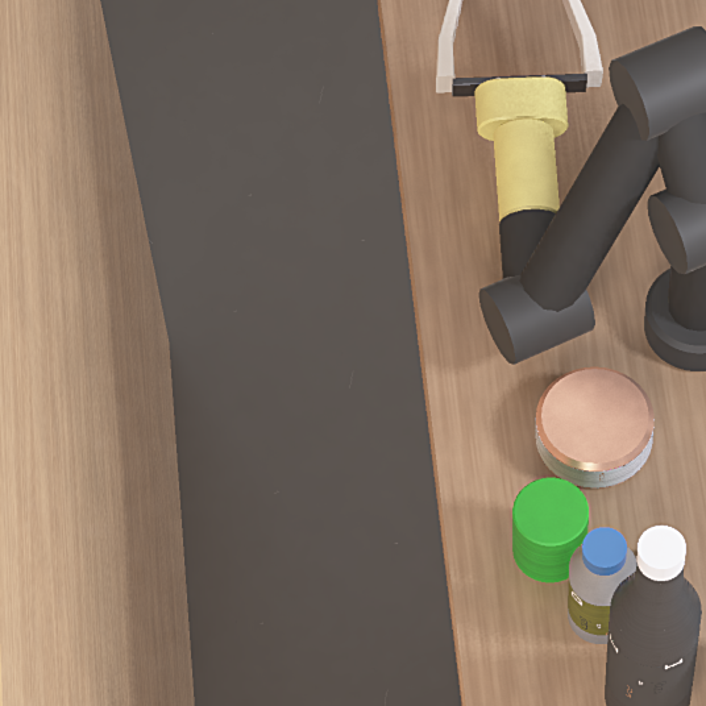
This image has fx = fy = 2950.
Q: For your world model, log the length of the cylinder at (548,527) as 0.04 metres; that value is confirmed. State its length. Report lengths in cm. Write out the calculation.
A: Real size = 4.0 cm (as stated)
There's nothing to calculate: the length is 4.0 cm.
